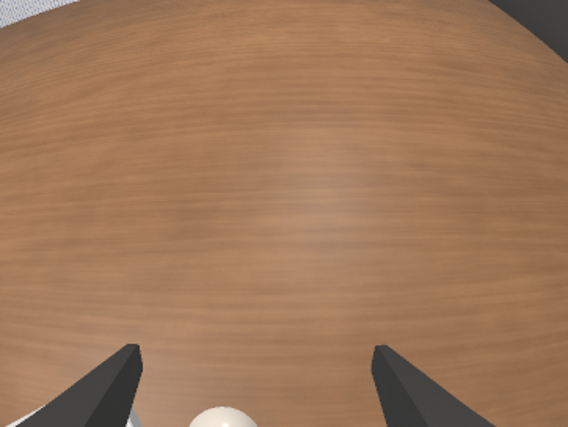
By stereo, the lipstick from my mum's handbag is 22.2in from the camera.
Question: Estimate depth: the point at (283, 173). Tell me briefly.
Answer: Estimated at 9.9in.

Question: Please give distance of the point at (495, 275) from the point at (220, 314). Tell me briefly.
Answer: Approximately 6.3in.

